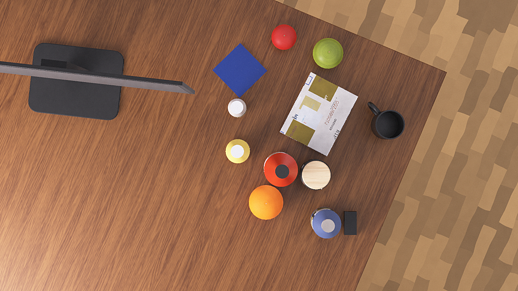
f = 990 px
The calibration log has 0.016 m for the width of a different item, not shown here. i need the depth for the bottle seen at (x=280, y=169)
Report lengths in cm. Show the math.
True span ≈ 7.5 cm
Endpoints: (264, 169), (297, 169)
Apparent span = 297 - 264 = 33 px
Distance from the camera = focal length · true span / apparent span = 990 · 7.5 / 33 = 225.0 cm
